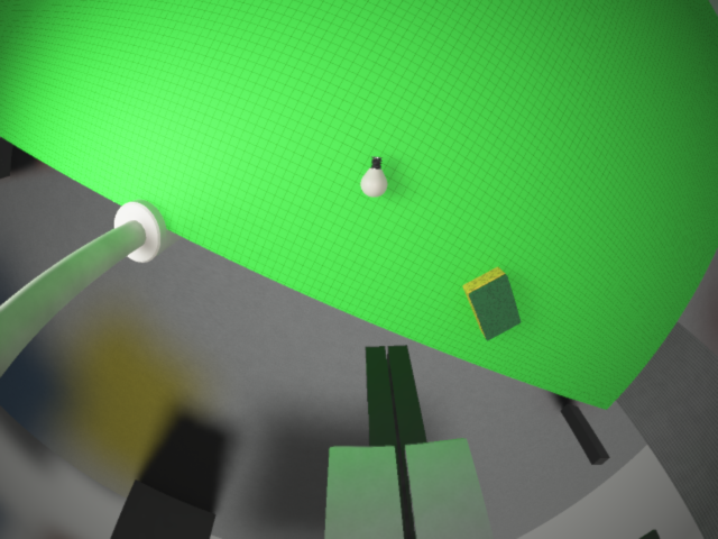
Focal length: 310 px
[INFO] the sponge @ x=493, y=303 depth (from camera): 39.6 cm.
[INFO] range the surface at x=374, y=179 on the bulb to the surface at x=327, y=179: 6.1 cm.
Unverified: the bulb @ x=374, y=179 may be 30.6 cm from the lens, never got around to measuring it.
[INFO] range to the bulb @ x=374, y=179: 32.8 cm.
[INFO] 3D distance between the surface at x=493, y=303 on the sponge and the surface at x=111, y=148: 58.7 cm.
